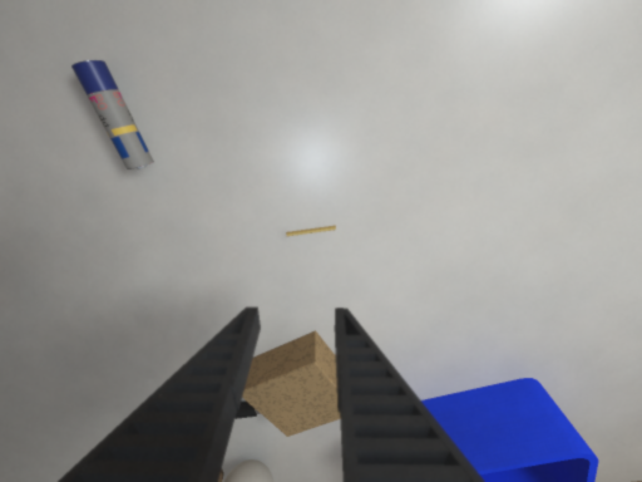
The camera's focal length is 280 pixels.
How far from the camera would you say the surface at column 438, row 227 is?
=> 184 millimeters.
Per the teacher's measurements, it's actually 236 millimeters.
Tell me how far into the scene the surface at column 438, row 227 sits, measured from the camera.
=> 236 millimeters.
